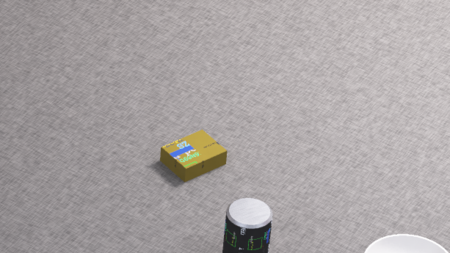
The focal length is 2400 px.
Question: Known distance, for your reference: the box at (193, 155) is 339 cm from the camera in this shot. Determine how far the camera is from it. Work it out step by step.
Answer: Depth: about 339.0 cm (as stated)
No estimate is needed, so the answer is 339.0 cm.
